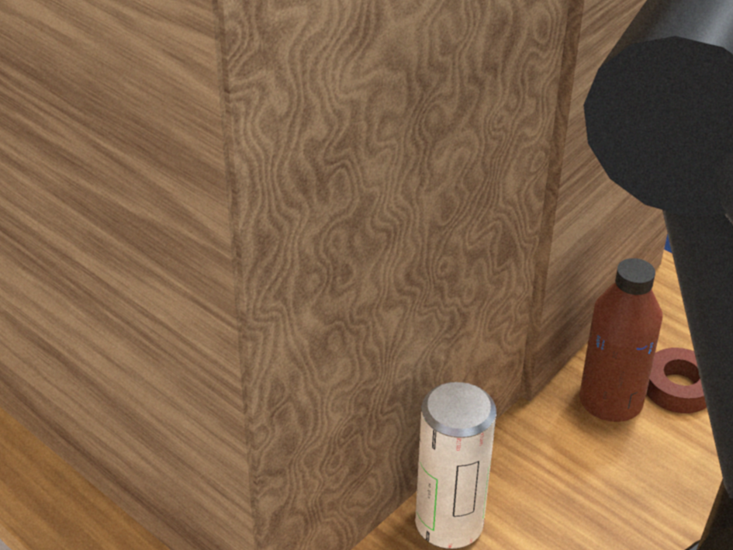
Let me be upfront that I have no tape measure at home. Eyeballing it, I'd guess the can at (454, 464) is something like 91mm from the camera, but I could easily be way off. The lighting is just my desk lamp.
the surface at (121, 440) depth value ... 904mm
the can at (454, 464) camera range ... 877mm
